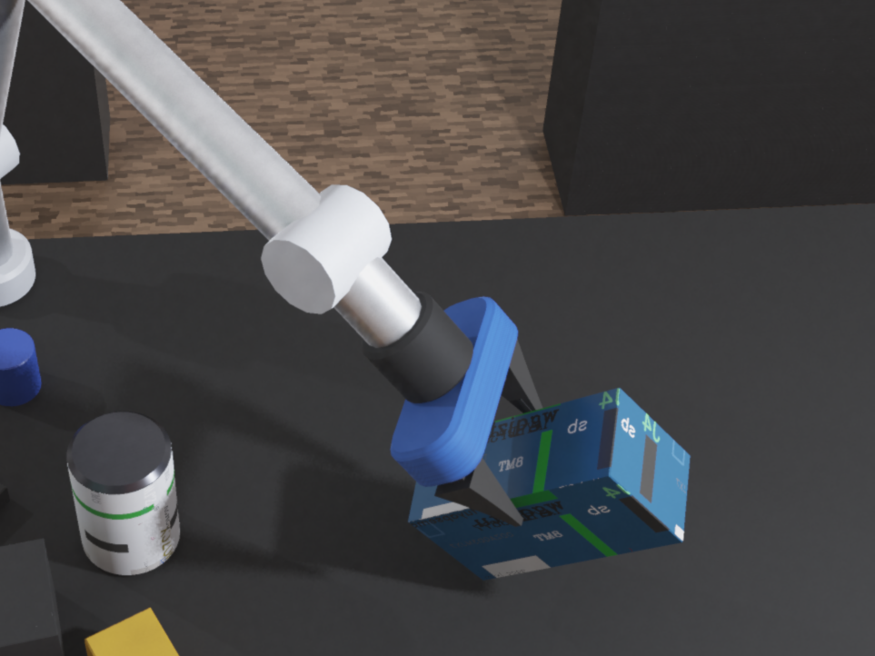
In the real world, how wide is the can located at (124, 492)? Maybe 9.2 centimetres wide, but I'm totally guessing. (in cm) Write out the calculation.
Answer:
Distance from the camera: about 108.5 cm
Opposite edges: (73, 498), (175, 488)
Apparent size = sqrt((175 - 73)^2 + (498 - 488)^2) = 102 px
Focal length: about 1530 px
Physical size = distance from the camera * apparent size / focal length = 108.5 * 102 / 1530 = 7.2 cm
